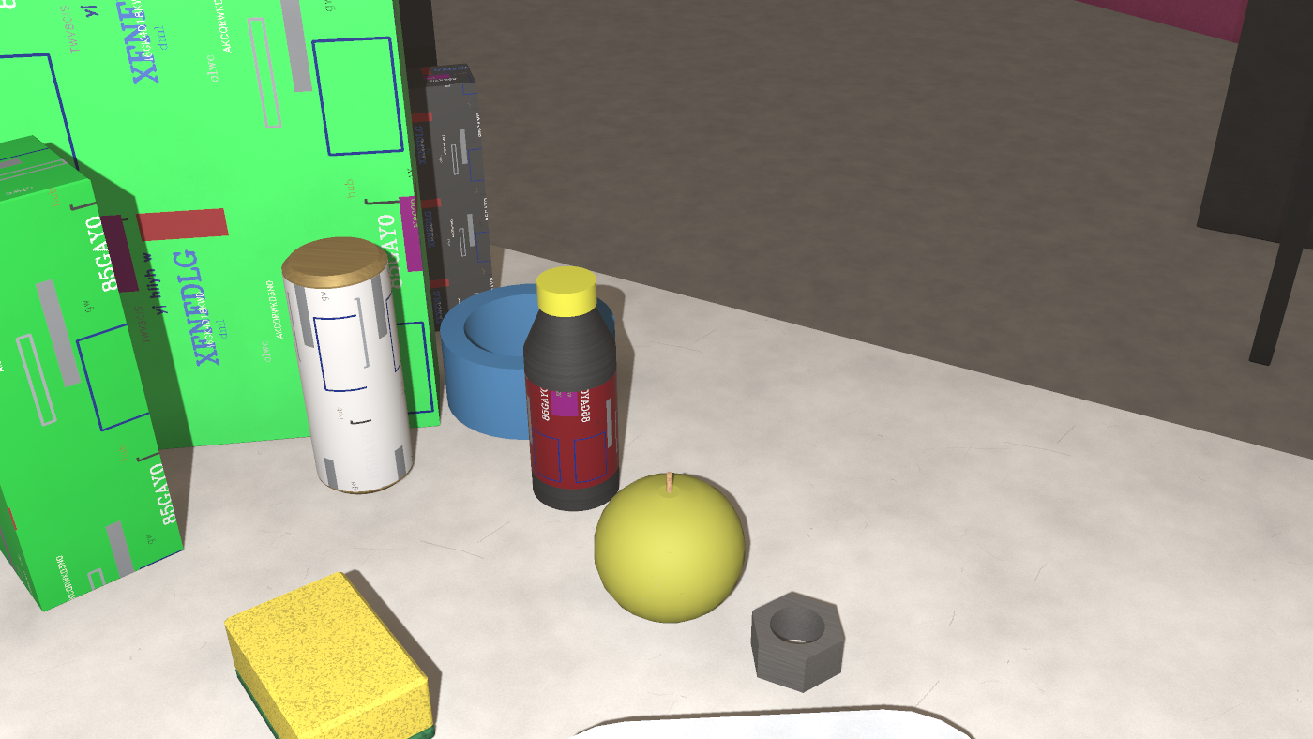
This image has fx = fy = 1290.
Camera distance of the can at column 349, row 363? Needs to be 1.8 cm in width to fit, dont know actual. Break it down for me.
Actual size ≈ 5.1 cm
Edge pixels: (299, 373), (399, 357)
Apparent size = sqrt((399 - 299)^2 + (373 - 357)^2) = 101 px
Depth = focal length * actual size / apparent size = 1290 * 5.1 / 101 = 65.1 cm
